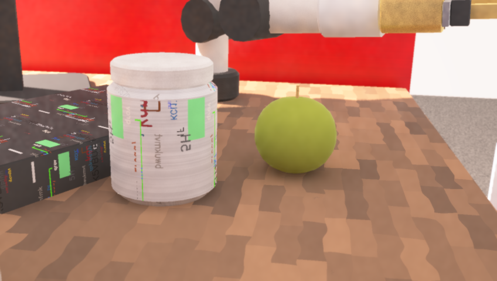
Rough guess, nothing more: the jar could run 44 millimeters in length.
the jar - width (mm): 74
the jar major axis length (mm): 112
